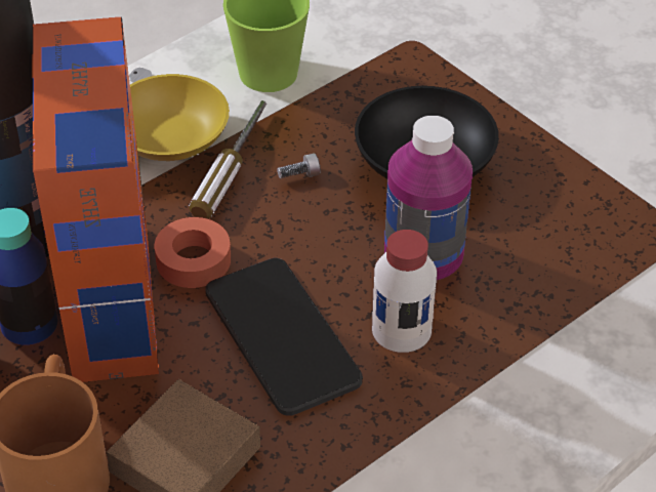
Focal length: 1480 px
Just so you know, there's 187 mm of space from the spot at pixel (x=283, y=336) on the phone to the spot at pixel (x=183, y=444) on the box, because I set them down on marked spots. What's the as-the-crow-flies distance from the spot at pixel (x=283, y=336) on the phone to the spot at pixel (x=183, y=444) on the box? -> 187 mm
